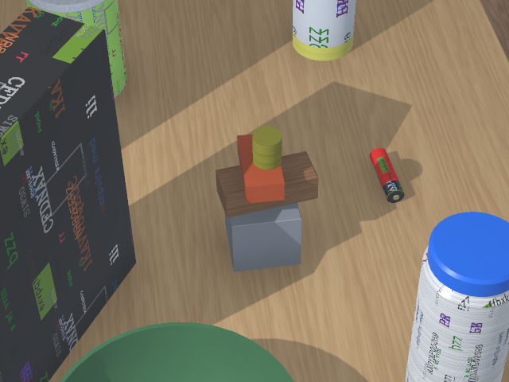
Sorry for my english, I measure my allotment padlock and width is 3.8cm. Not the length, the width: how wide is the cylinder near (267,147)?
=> 1.9cm
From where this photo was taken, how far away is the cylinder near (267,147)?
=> 77.5cm
